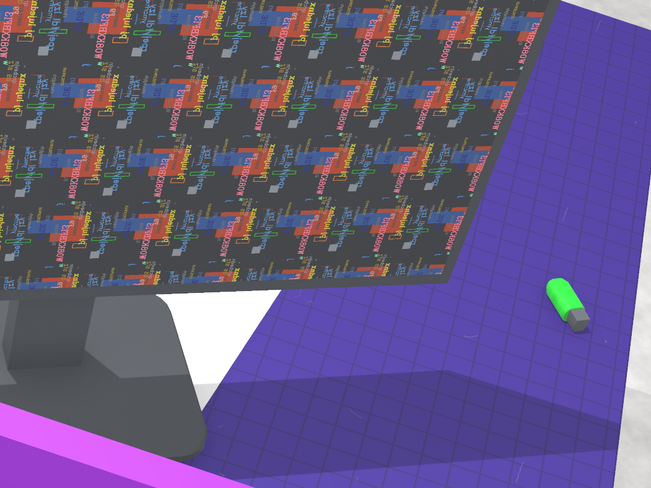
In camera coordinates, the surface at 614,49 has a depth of 1.81 metres.
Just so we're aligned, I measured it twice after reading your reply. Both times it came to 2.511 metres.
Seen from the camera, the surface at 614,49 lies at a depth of 2.511 metres.
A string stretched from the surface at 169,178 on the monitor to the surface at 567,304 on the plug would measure 0.613 metres.
